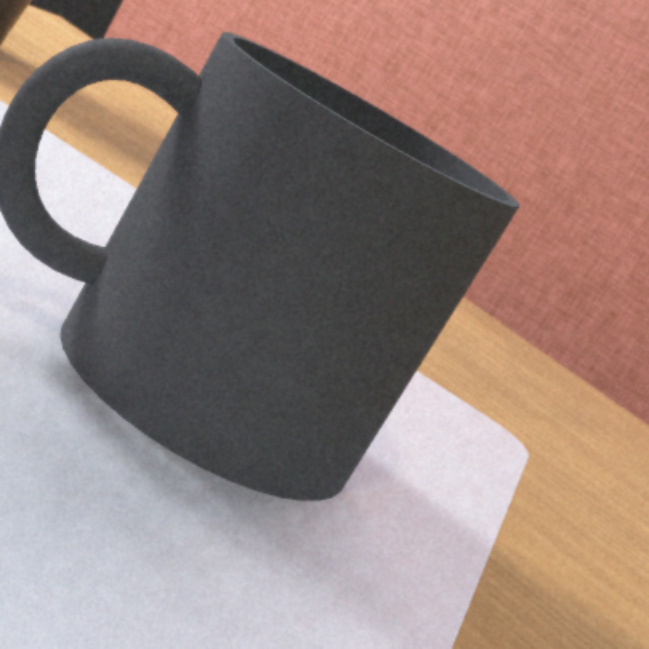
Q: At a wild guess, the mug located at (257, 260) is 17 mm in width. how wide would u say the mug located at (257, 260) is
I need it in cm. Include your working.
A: Distance ~ 29.4 cm
Endpoints: (7, 111), (417, 368)
Apparent size = sqrt((417 - 7)**2 + (368 - 111)**2) = 484 px
Focal length ~ 1250 px
Real size = distance * apparent size / focal length = 29.4 * 484 / 1250 = 11.4 cm
